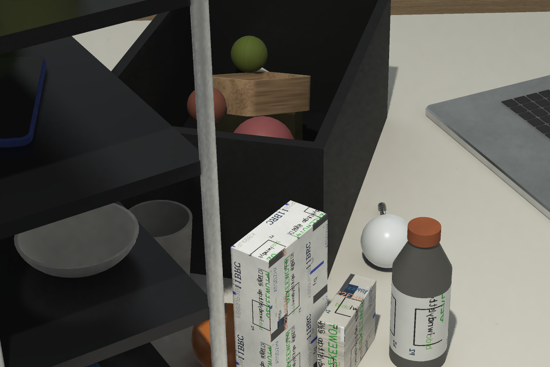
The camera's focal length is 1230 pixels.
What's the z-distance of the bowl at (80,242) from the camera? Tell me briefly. I'd say 1084 mm.
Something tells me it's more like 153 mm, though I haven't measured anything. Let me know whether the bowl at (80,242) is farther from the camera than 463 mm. yes
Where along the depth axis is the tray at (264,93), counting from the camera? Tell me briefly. Somewhere near 1346 mm.
